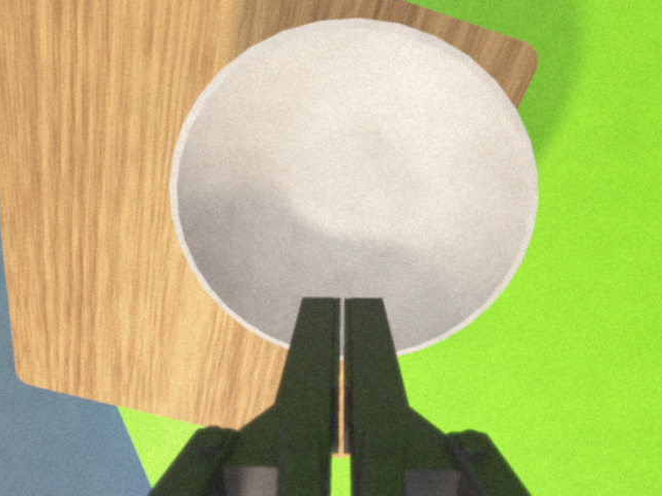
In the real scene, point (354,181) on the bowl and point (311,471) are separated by 0.163 meters, point to point.
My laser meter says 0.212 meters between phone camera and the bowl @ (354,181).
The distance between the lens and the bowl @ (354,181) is 0.212 meters.
